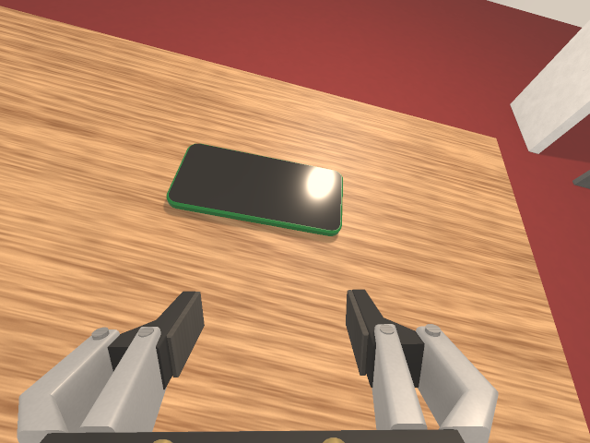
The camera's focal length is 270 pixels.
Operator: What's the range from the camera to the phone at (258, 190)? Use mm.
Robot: 231 mm
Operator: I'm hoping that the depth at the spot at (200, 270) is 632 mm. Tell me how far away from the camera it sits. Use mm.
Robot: 197 mm
